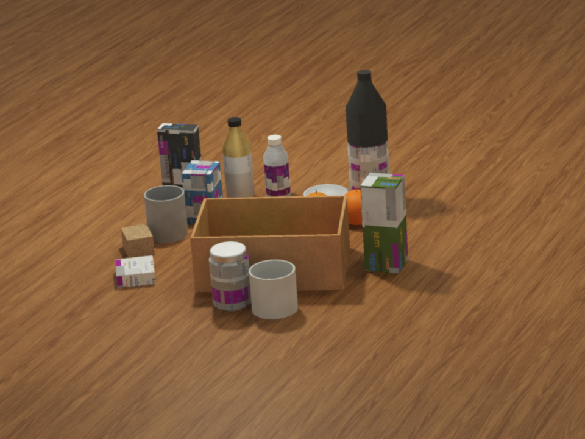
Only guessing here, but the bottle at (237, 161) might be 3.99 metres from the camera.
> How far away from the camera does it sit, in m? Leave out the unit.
4.13
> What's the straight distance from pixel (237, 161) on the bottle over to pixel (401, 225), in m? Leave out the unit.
0.5
